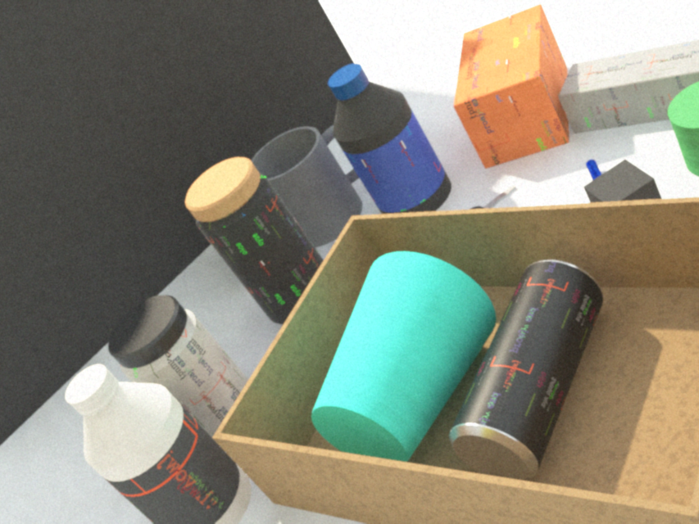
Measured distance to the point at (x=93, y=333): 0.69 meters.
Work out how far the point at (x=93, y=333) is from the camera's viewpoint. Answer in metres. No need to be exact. 0.69 meters
